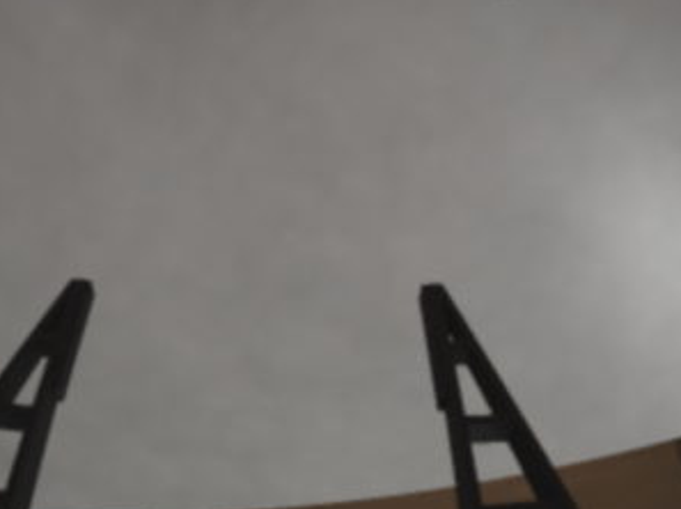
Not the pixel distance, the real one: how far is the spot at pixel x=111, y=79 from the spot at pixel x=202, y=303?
Approximately 3.9 inches
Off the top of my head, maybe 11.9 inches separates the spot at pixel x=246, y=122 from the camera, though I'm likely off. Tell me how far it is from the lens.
Approximately 8.3 inches
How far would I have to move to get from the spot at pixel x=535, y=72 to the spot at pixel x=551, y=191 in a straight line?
Approximately 1.8 inches
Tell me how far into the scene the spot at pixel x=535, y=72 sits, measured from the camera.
Approximately 7.9 inches
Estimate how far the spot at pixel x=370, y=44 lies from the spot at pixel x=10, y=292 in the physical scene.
Approximately 7 inches
